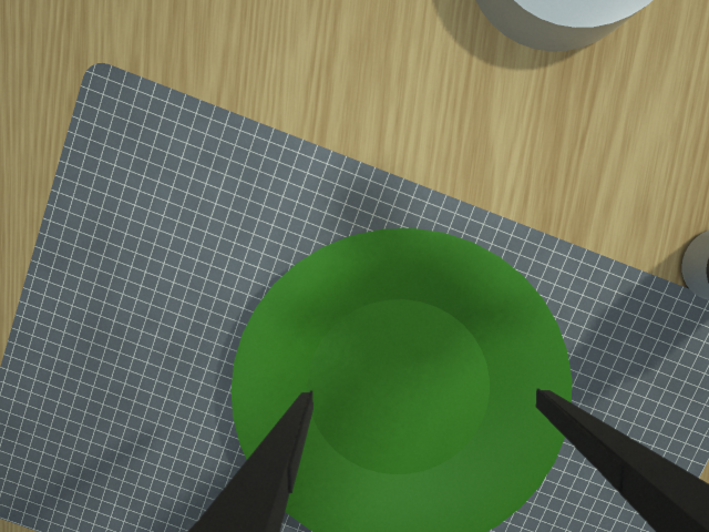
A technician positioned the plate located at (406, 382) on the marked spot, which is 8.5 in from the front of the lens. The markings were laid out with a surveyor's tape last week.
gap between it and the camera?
8.5 in.
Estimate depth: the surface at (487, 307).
Depth: 8 in.
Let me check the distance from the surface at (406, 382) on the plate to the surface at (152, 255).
6.8 in
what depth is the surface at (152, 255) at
Depth: 8.4 in.
